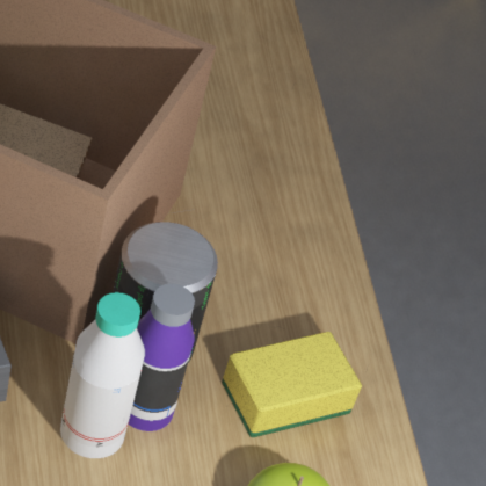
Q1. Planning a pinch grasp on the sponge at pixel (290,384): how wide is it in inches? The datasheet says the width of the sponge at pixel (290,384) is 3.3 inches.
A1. 3.3 inches

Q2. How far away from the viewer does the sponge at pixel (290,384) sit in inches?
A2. 62.7 inches

